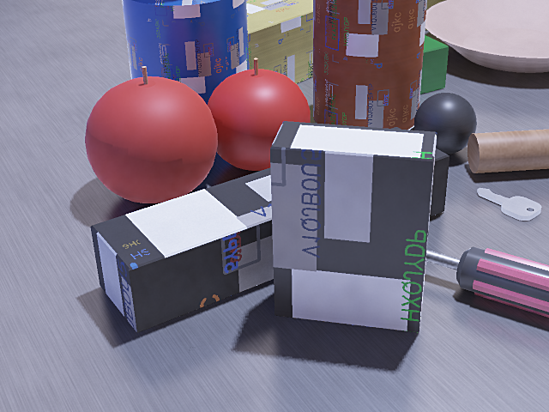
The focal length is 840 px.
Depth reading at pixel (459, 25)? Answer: Maybe 0.731 meters.
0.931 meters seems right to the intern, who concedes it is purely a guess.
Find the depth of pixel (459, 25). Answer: Pixel (459, 25) sits about 0.731 meters away.
